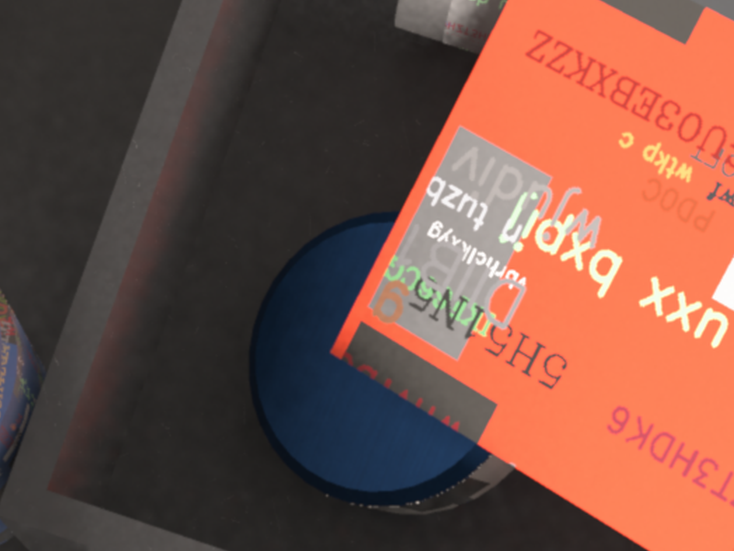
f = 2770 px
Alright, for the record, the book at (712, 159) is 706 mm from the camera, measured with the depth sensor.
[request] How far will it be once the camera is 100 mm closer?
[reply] 606 mm
